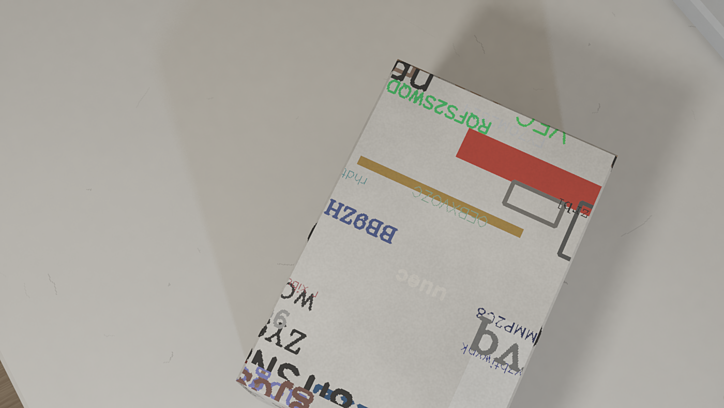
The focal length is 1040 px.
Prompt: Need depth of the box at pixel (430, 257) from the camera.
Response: 317mm

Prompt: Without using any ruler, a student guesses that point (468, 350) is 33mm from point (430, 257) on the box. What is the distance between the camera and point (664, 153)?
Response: 396mm

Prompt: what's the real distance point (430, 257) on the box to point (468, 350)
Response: 31mm

